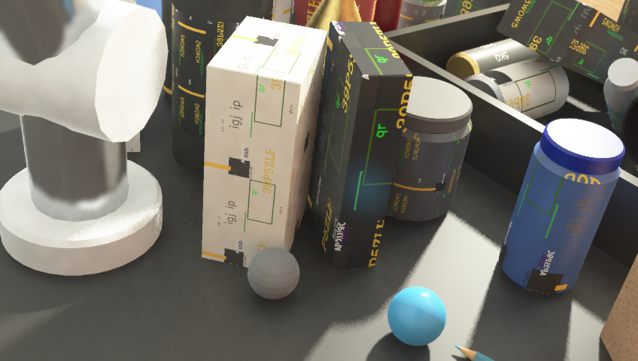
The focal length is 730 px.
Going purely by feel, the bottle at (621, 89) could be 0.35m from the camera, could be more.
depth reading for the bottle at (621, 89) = 0.72m
